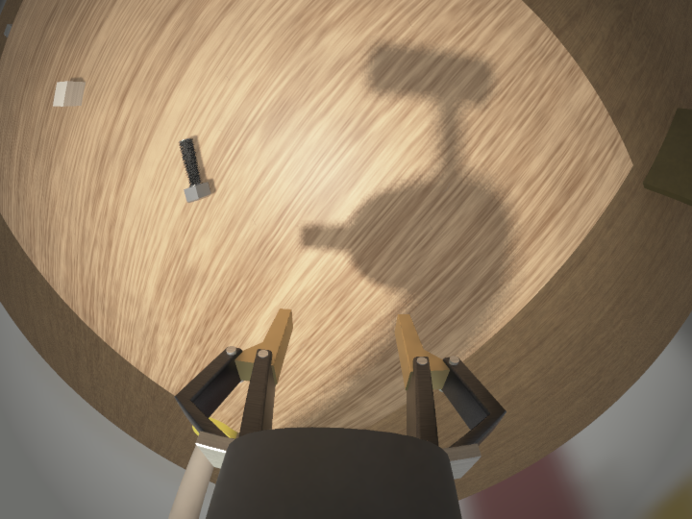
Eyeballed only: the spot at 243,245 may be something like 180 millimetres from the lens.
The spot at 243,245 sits 269 millimetres from the camera.
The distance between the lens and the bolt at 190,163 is 218 millimetres.
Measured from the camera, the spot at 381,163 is 232 millimetres away.
